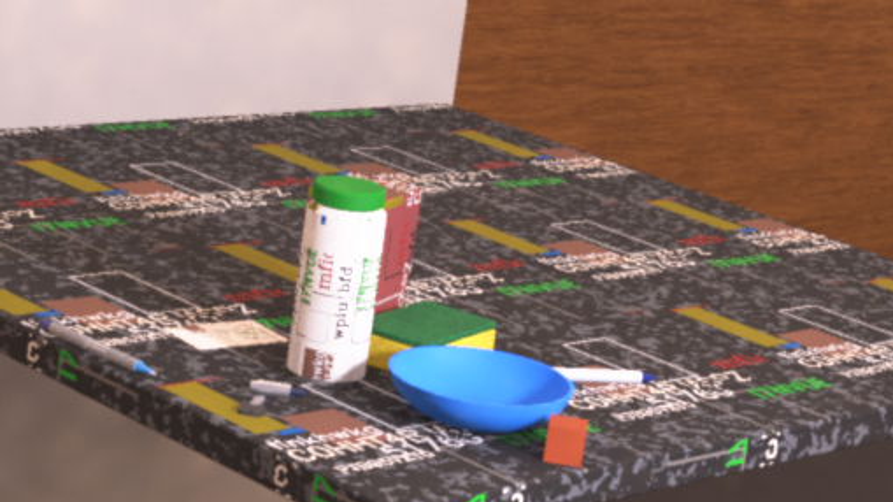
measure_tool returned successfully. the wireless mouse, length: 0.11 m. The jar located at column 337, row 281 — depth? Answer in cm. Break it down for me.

Real size ≈ 15.9 cm
Endpoints: (324, 385), (350, 176)
Size in pixels = √((350 − 324)² + (385 − 176)²) = 211 px
Focal length ≈ 2710 px
Depth = focal length × real size / size in pixels = 2710 × 15.9 / 211 = 204.2 cm
